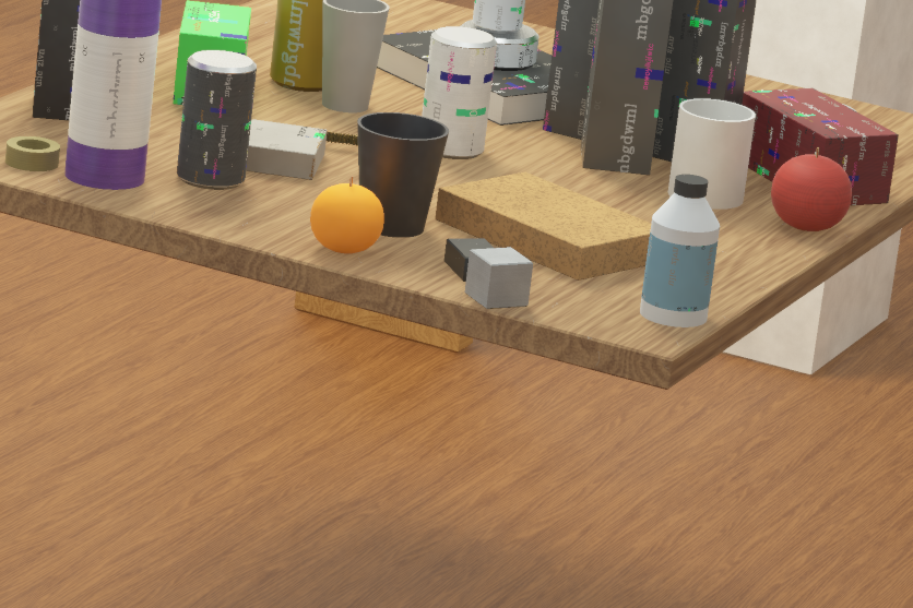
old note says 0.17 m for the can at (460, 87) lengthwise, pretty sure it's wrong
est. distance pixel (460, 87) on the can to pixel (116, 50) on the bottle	0.4 m
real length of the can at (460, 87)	0.13 m
